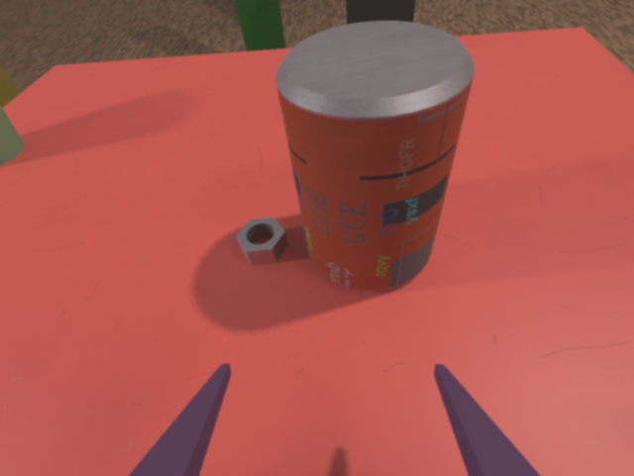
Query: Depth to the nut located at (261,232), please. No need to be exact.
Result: 22 centimetres
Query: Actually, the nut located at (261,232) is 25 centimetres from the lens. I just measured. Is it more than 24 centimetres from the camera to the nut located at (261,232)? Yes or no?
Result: Yes
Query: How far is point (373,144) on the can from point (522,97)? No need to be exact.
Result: 29 centimetres
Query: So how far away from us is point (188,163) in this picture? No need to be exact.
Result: 32 centimetres
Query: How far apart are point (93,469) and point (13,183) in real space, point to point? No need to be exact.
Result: 29 centimetres
